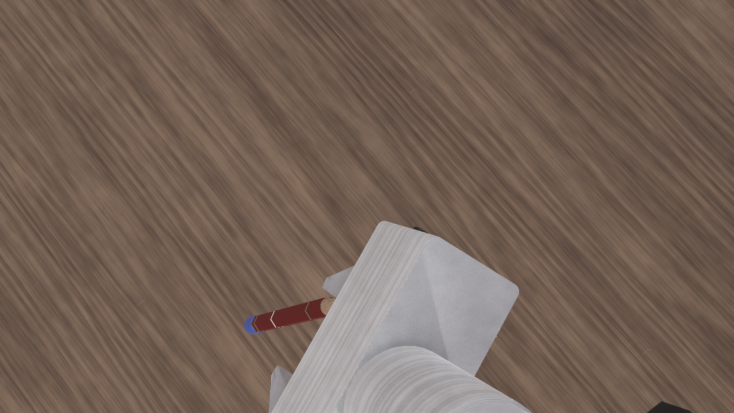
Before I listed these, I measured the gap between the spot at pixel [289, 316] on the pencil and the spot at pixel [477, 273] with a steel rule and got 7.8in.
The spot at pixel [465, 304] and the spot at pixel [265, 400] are 23.4in apart.
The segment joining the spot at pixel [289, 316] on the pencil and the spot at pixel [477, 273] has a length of 7.8in.
